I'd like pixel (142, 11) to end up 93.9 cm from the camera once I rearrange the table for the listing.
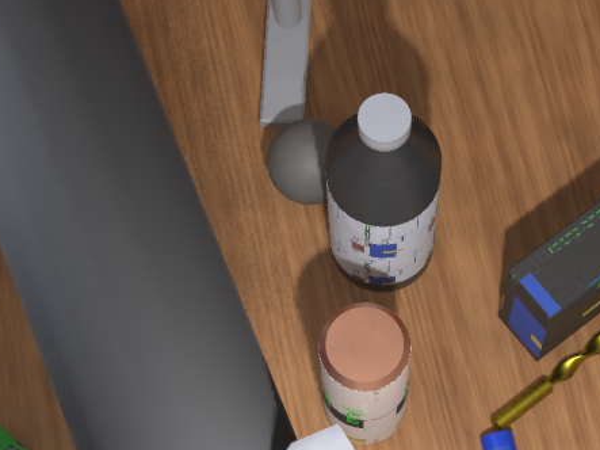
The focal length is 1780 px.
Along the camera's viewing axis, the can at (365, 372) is 101.3 cm out.
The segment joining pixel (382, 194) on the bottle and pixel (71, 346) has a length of 46.8 cm.
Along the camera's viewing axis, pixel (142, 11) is 125.1 cm out.
